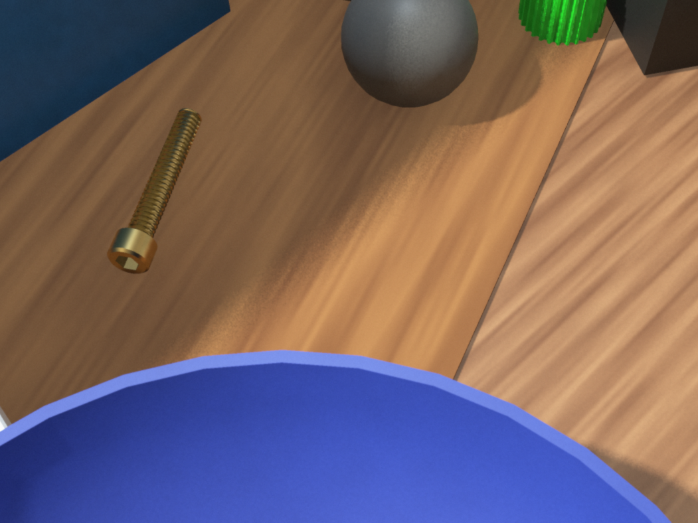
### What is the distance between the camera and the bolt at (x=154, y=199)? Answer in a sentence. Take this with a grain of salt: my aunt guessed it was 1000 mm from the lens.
Relative to the camera, the bolt at (x=154, y=199) sits at a depth of 285 mm.

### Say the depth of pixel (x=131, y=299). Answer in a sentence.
The camera is separated from pixel (x=131, y=299) by 277 mm.

